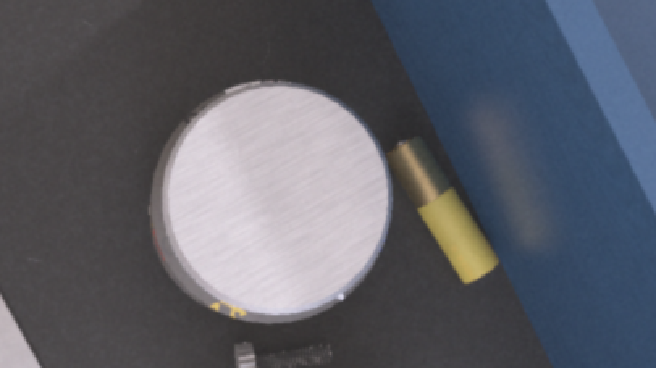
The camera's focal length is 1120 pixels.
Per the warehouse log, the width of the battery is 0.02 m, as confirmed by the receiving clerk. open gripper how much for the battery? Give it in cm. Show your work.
True size = 2.0 cm (your figure)
No estimate is needed, so the answer is 2.0 cm.
